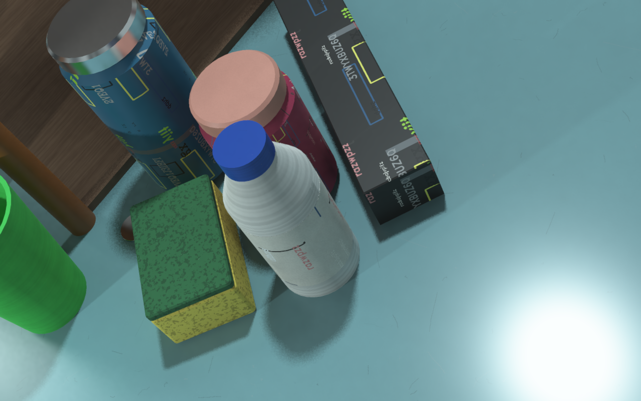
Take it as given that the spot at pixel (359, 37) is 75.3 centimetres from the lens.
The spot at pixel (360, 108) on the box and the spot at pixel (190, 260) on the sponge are 17.6 centimetres apart.
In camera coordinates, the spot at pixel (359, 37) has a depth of 75.3 centimetres.
